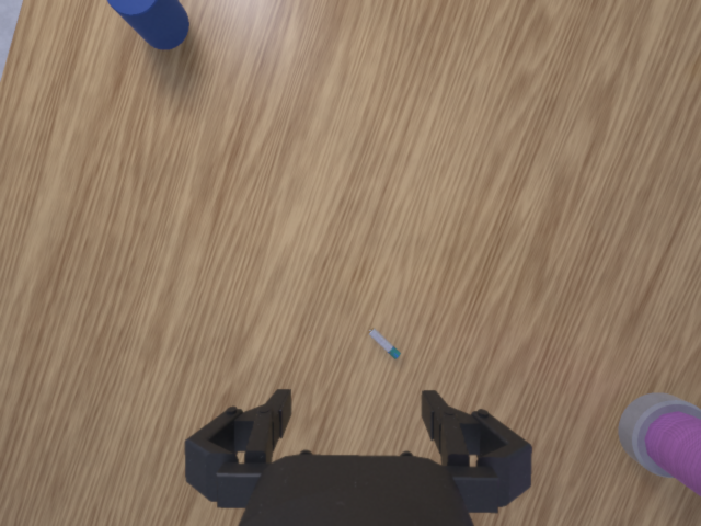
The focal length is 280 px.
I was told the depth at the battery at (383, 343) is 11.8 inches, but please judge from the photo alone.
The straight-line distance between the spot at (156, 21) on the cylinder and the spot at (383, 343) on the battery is 16.7 inches.
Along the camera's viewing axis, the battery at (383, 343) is 12.9 inches out.
